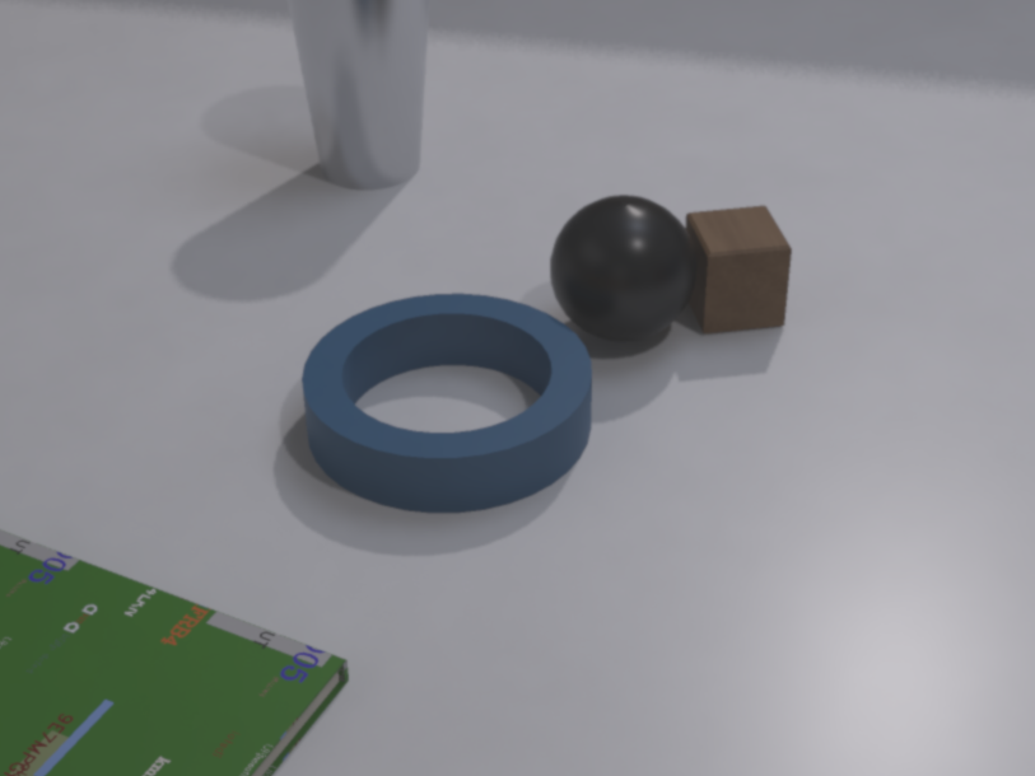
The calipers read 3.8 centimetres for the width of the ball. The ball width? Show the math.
Real size = 3.8 cm (as stated)
There's nothing to calculate: the width is 3.8 cm.
